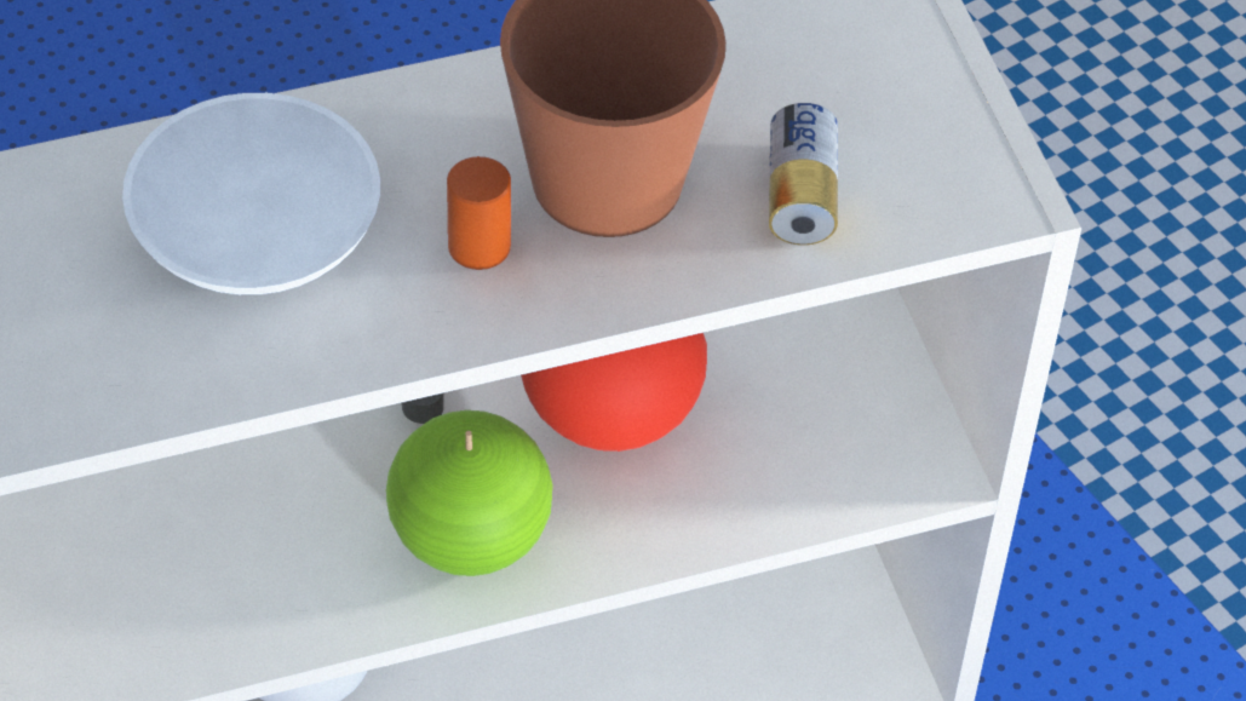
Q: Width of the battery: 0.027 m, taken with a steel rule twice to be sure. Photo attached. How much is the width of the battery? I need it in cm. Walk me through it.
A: Real span ≈ 2.7 cm, as given
There's nothing to calculate: the width is 2.7 cm.
